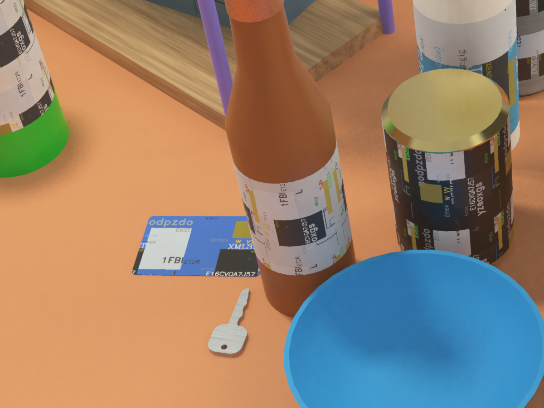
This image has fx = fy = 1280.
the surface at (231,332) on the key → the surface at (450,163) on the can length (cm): 17.2
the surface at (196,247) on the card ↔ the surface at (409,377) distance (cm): 18.3
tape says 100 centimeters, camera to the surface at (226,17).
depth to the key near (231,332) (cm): 79.7
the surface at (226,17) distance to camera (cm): 100
